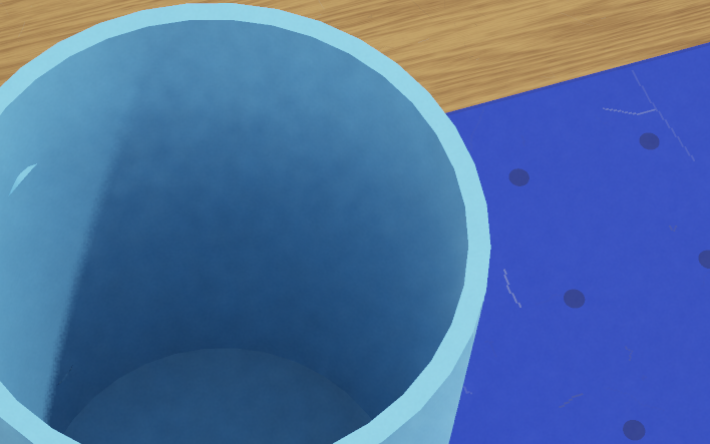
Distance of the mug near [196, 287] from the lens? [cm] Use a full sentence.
Seen from the camera, the mug near [196, 287] lies at a depth of 33.2 cm.

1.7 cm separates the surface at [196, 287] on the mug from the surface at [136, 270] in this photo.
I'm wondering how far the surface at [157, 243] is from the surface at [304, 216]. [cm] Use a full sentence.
As the crow flies, the surface at [304, 216] to the surface at [157, 243] is 2.9 cm.

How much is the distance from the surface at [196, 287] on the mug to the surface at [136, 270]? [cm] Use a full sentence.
In the real scene, the surface at [196, 287] on the mug and the surface at [136, 270] are separated by 1.7 cm, point to point.

